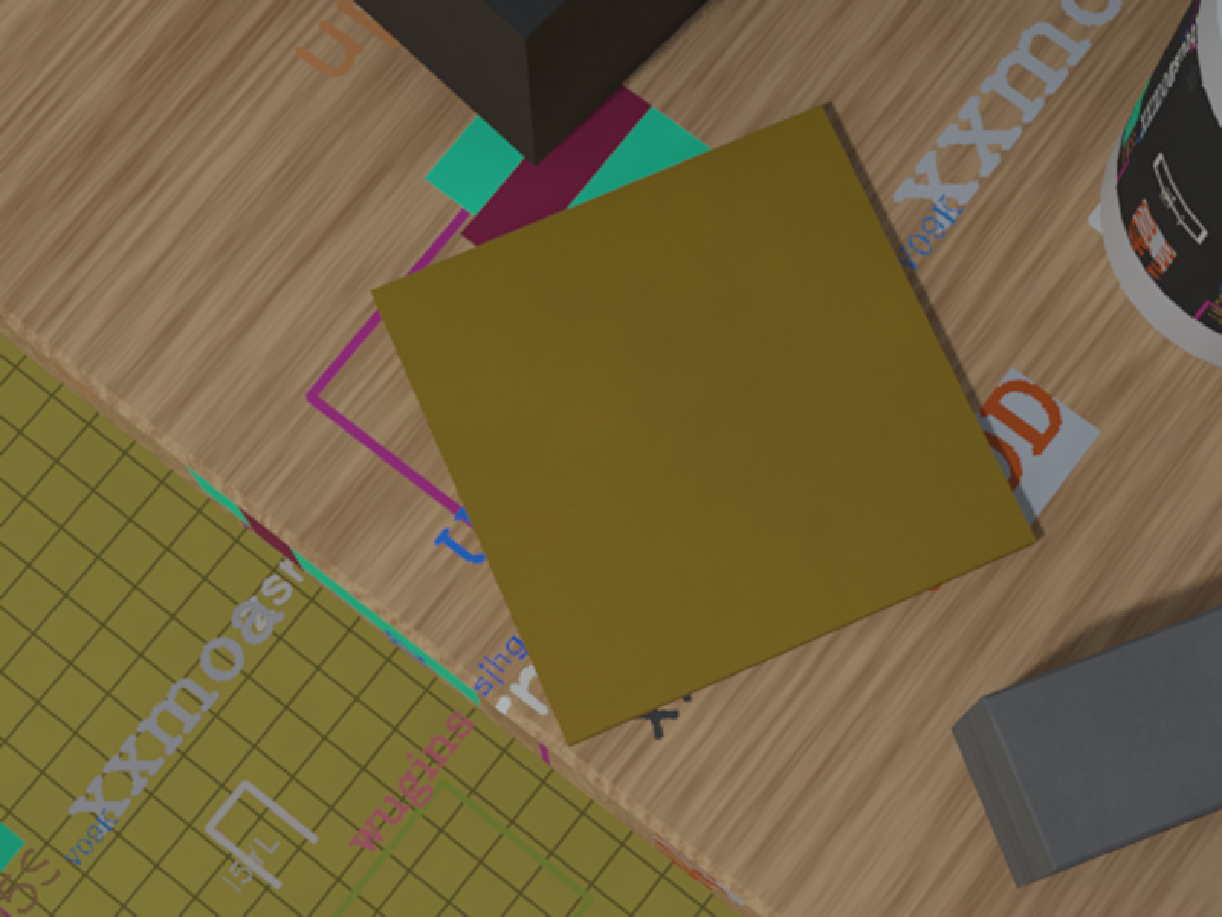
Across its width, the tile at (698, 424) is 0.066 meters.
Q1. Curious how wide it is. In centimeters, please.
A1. The true width of the tile at (698, 424) is 6.6 centimetres.

